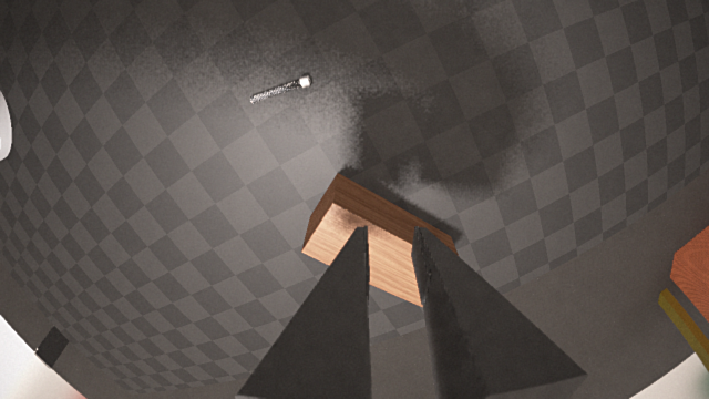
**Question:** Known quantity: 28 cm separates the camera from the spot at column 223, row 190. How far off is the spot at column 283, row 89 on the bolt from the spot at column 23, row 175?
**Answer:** 38.4 cm

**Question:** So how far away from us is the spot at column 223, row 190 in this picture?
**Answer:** 28 cm

